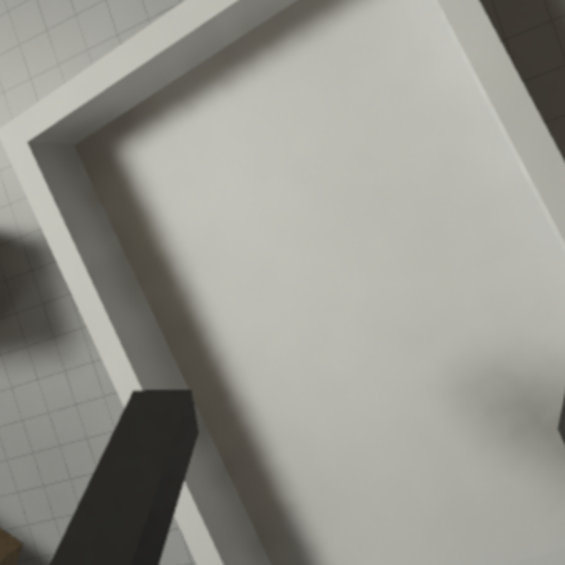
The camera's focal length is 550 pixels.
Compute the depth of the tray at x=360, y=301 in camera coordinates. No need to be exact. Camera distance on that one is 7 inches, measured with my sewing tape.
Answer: The depth is 7 inches.
